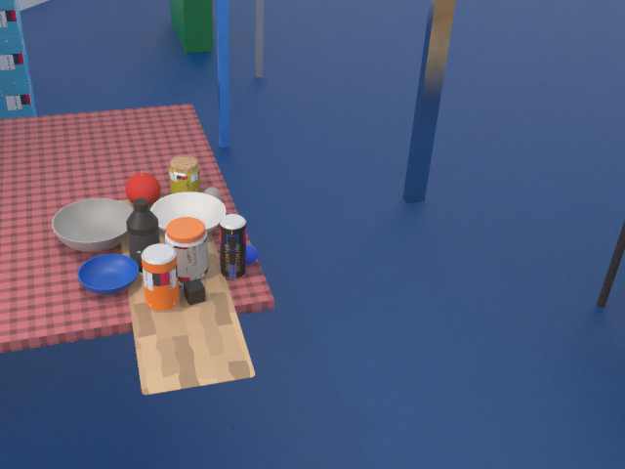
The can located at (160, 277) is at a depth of 147 centimeters.
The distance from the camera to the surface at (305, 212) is 300 centimeters.
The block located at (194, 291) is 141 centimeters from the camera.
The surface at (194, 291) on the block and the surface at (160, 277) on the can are 8 centimeters apart.
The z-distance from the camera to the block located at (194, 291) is 141 centimeters.
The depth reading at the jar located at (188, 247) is 143 centimeters.
